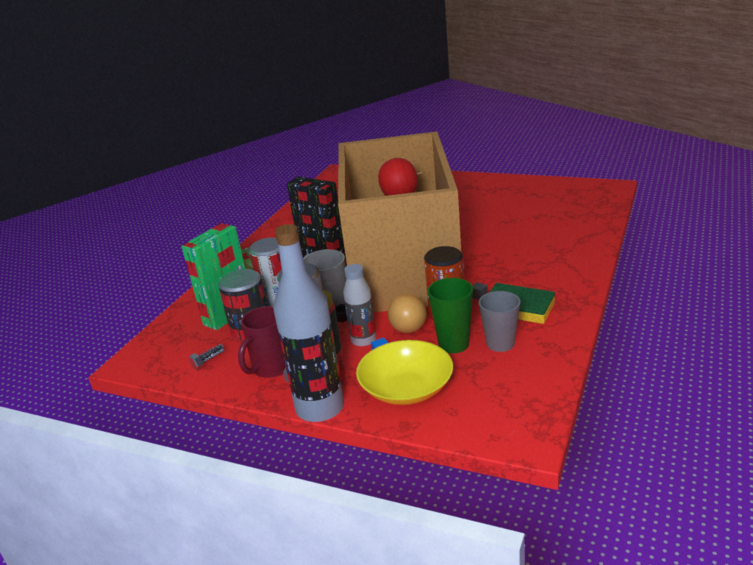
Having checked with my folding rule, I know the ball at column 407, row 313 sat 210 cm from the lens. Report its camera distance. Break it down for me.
Distance from the camera ≈ 210.0 cm (from the question)
No estimate is needed, so the answer is 210.0 cm.
